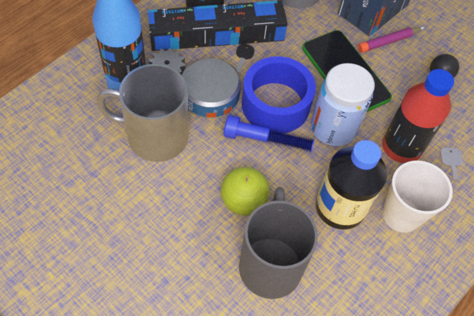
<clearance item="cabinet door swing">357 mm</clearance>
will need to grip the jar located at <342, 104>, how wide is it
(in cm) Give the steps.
Distance from the camera ≈ 75.8 cm
Edges: (319, 95), (365, 113)
Size in the image = √((365 − 319)² + (113 − 95)²) = 49 px
Focal length ≈ 600 px
Actual size = distance from the camera × size in the image / focal length = 75.8 × 49 / 600 = 6.2 cm
